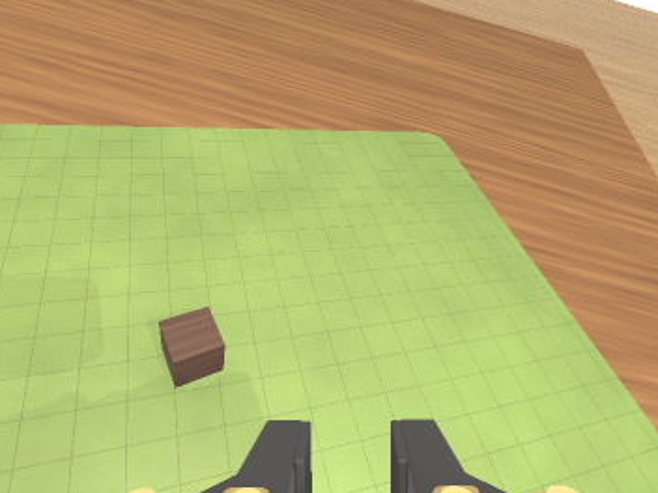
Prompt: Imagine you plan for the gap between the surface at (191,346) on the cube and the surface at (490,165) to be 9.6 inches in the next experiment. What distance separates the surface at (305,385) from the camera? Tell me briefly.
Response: Close to 7.2 inches.

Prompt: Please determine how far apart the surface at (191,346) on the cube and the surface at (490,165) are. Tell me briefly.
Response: They're about 9.8 inches apart.

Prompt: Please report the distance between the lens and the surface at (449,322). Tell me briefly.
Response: 8.6 inches, roughly.

